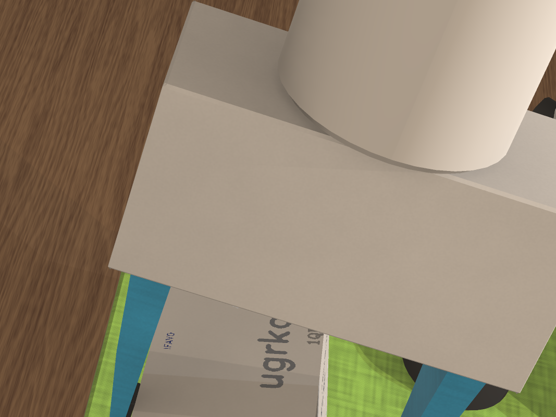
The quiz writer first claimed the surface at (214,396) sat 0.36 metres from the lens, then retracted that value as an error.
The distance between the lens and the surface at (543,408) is 0.896 metres.
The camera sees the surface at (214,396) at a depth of 0.457 metres.
